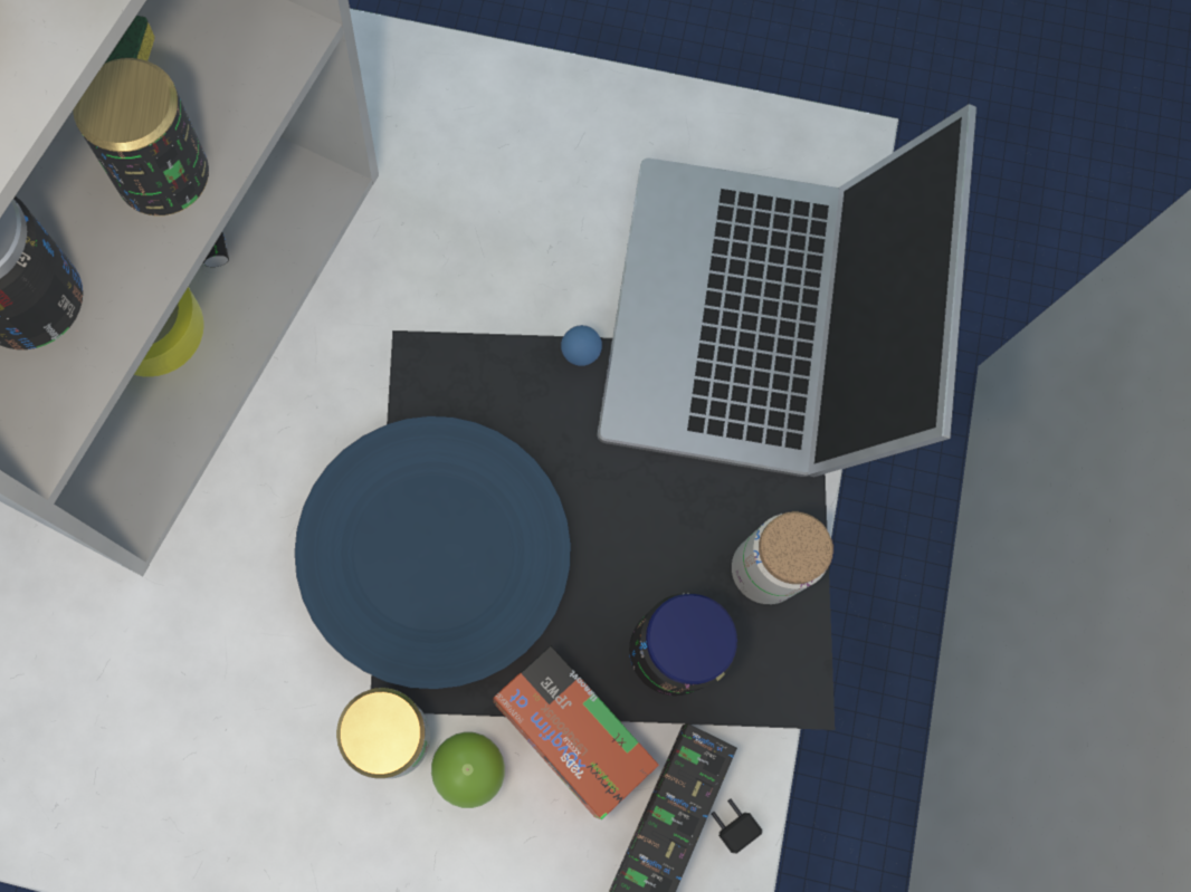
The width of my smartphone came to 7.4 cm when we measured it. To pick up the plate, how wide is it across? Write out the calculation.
Distance from the camera ≈ 114.1 cm
Endpoints: (294, 552), (569, 552)
Size in the image = 569 − 294 = 275 px
Focal length ≈ 1210 px
Actual size = distance from the camera × size in the image / focal length = 114.1 × 275 / 1210 = 25.9 cm
